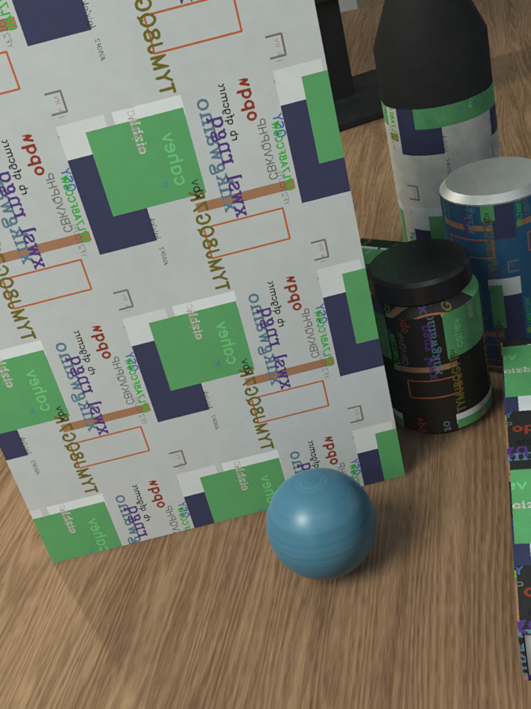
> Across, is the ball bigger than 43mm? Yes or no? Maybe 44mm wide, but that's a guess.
yes
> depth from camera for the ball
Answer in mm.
456mm
